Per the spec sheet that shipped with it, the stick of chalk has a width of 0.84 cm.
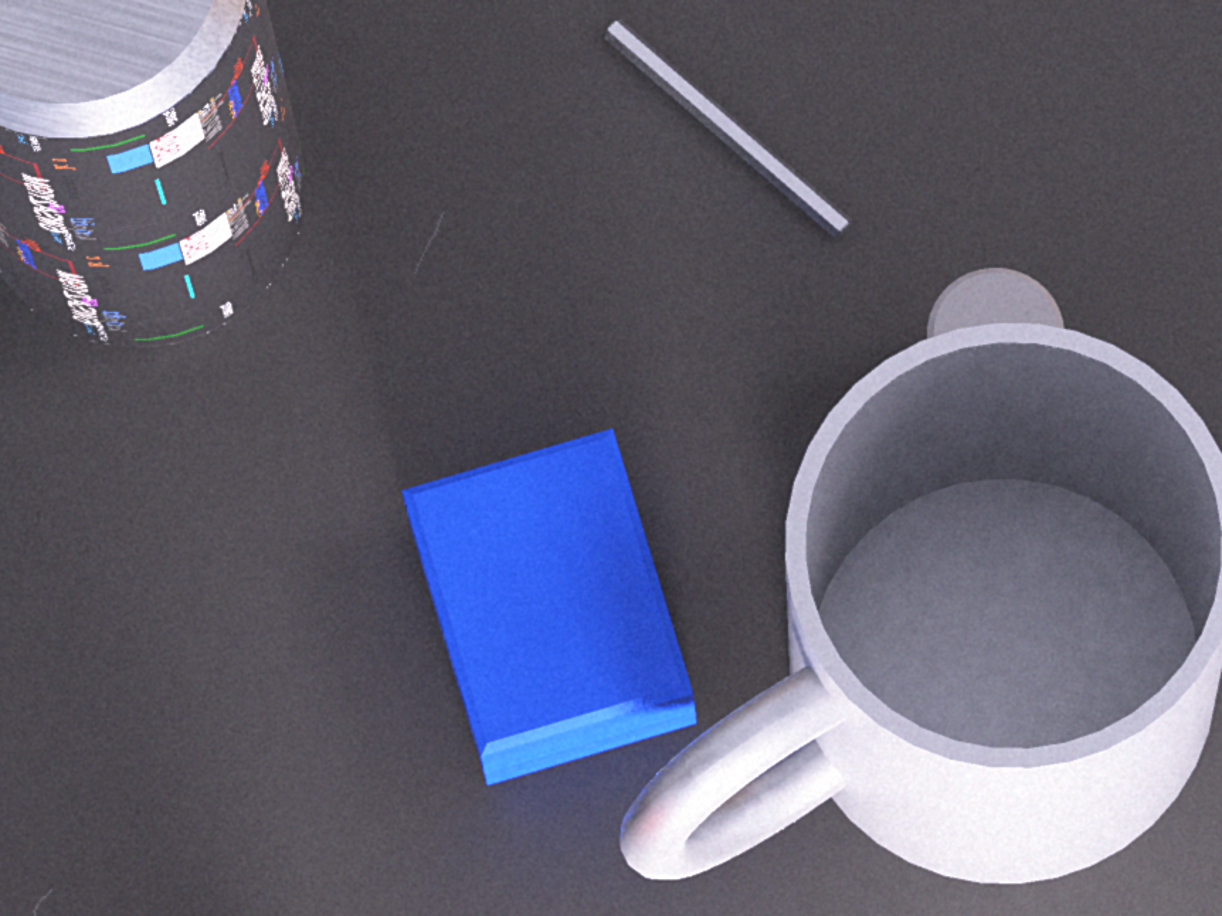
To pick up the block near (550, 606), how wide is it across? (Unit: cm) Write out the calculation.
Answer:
Depth ≈ 133.5 cm
Edge pixels: (445, 637), (656, 574)
Size in the image = √((656 − 445)² + (637 − 574)²) = 220 px
Focal length ≈ 8520 px
True size = depth × size in the image ÷ focal length = 133.5 × 220 ÷ 8520 = 3.4 cm
